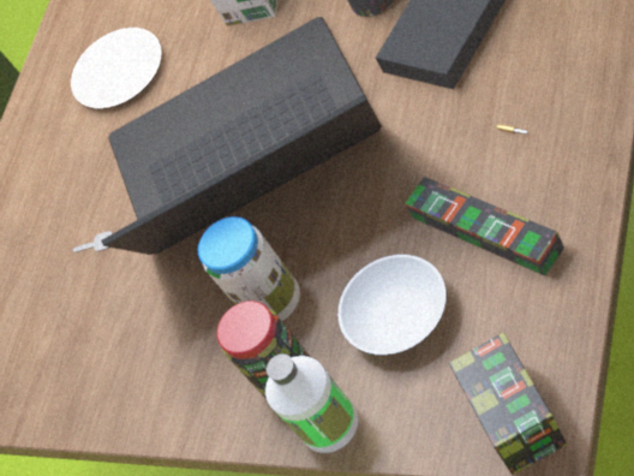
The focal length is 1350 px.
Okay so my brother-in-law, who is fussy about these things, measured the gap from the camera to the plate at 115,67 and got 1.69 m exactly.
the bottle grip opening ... 0.06 m.
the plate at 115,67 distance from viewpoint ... 1.69 m.
